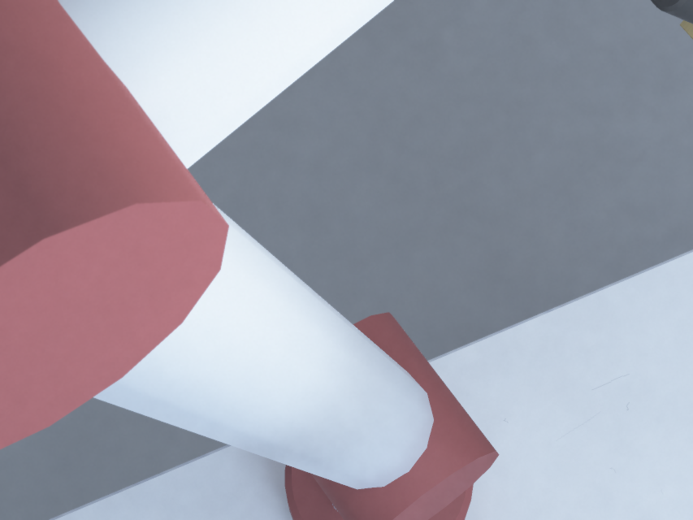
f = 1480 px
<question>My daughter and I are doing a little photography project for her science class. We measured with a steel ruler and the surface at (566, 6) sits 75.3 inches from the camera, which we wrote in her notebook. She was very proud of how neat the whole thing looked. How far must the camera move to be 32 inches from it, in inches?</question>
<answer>43.3 inches</answer>
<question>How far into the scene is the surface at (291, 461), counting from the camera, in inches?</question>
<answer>22.6 inches</answer>
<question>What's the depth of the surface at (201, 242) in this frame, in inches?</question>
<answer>11.3 inches</answer>
